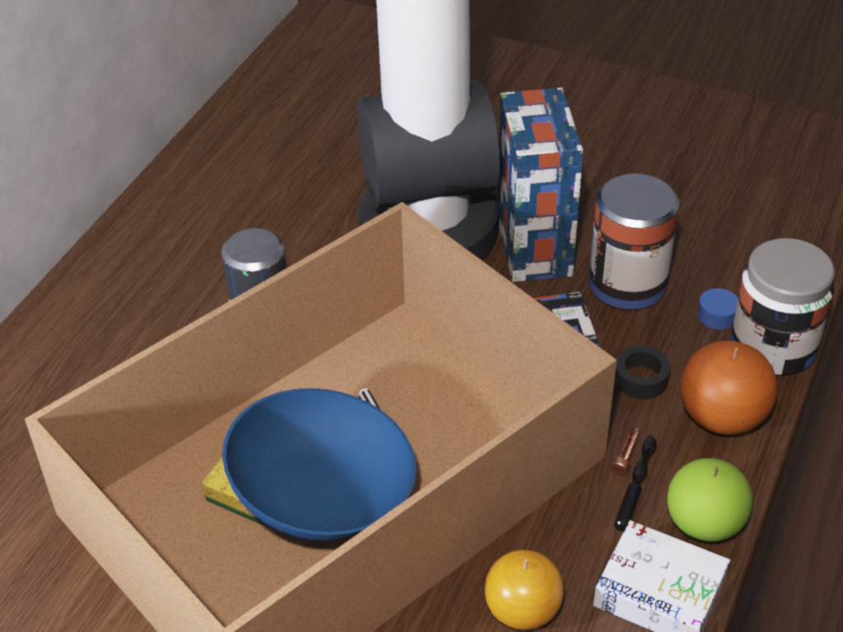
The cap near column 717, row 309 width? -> About 3.3 cm
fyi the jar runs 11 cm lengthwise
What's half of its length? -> 5.5 cm
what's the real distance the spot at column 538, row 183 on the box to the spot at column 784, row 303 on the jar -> About 24.7 cm
